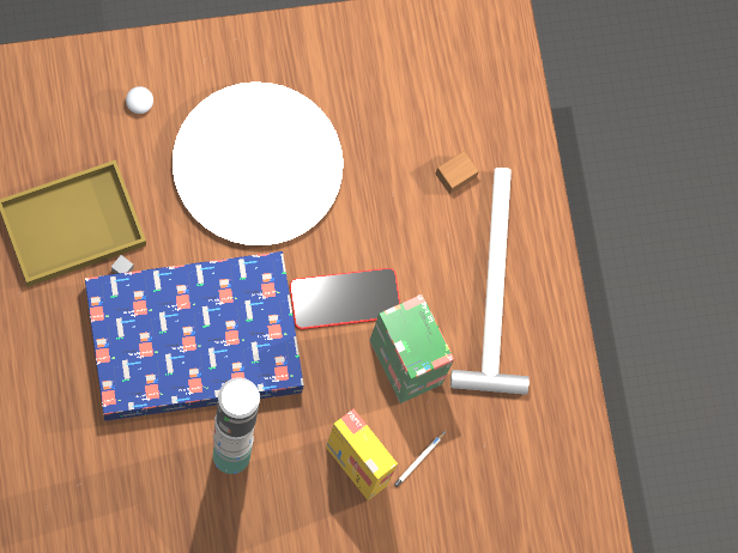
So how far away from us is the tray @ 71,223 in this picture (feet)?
12.6 feet
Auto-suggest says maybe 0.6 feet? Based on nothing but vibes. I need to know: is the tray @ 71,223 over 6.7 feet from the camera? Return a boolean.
true
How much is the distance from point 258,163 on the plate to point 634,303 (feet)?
3.4 feet
